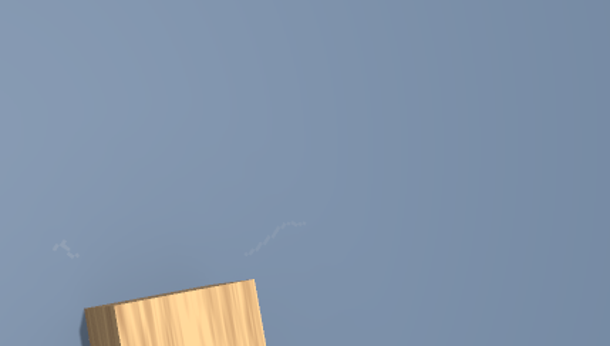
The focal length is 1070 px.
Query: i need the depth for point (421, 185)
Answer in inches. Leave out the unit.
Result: 9.7
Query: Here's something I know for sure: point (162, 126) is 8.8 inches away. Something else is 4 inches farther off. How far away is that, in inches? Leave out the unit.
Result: 12.8
